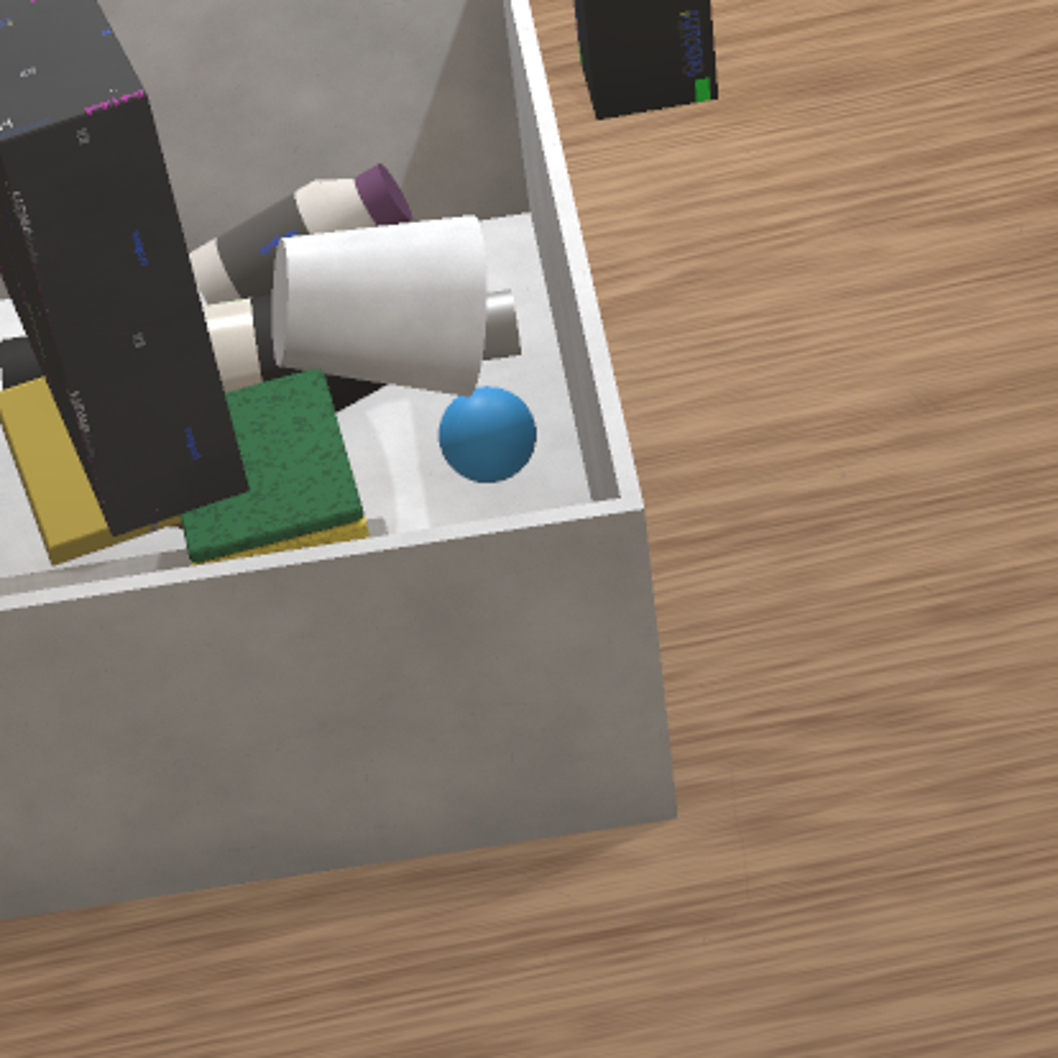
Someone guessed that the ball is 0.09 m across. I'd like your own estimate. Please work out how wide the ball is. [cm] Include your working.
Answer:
Distance ≈ 154.5 cm
Edge pixels: (440, 434), (535, 434)
Size in the image = 535 − 440 = 95 px
Focal length ≈ 3550 px
Real size = distance × size in the image ÷ focal length = 154.5 × 95 ÷ 3550 = 4.1 cm
